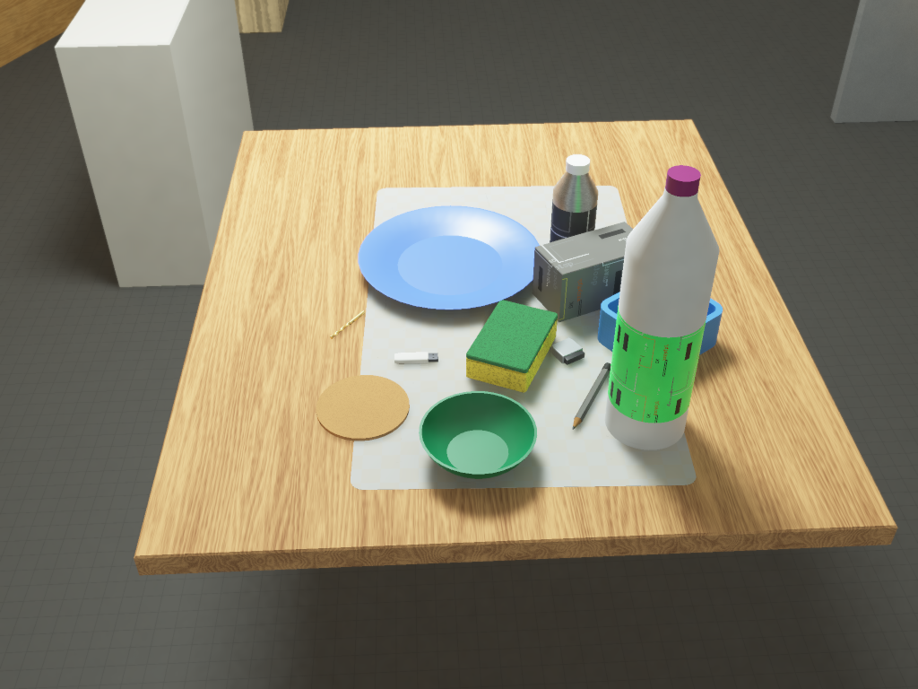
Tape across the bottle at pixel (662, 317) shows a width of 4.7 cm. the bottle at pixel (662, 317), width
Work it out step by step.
True size = 4.7 cm, as given
Answer: 4.7 cm
